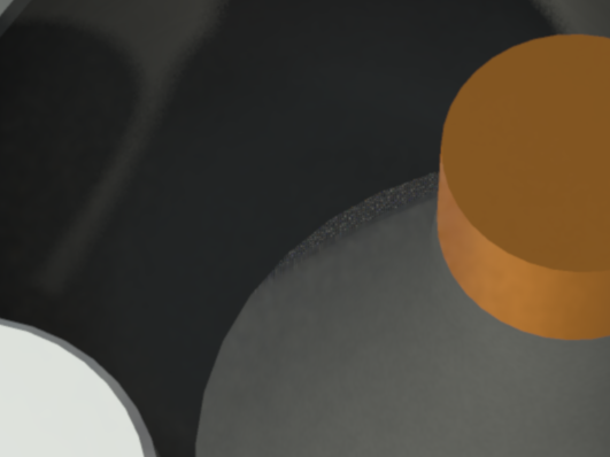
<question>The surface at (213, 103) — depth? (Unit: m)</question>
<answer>About 0.765 m.</answer>
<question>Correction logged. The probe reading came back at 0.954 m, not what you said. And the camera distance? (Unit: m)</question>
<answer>0.954 m.</answer>
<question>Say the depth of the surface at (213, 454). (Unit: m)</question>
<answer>About 0.59 m.</answer>
